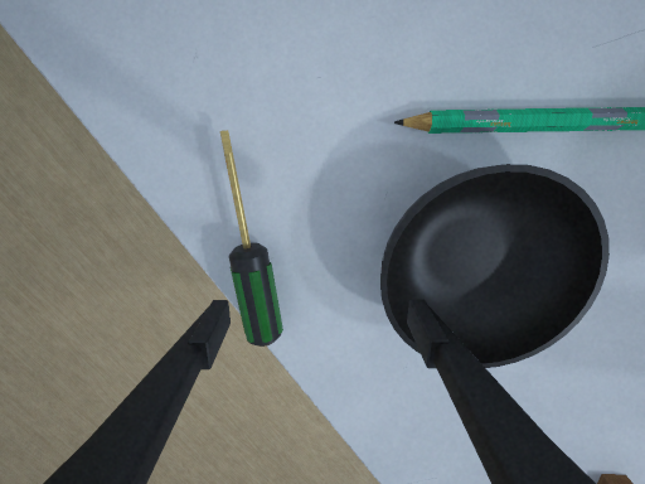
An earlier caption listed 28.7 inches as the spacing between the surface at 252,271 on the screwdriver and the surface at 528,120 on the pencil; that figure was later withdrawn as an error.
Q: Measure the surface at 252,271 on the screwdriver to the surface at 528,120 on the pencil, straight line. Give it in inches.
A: Looks like 5.8 inches.
